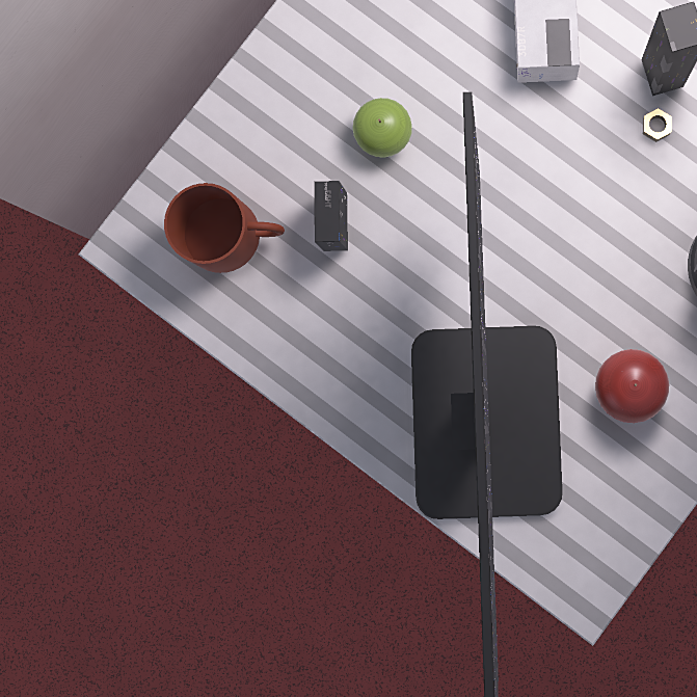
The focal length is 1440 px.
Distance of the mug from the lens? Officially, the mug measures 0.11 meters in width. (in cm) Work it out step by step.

Physical size = 11.0 cm, as given
Edge pixels: (171, 201), (251, 254)
Size in the image = sqrt((251 - 171)**2 + (254 - 201)**2) = 96 px
Distance from the camera = focal length * physical size / size in the image = 1440 * 11.0 / 96 = 165.0 cm
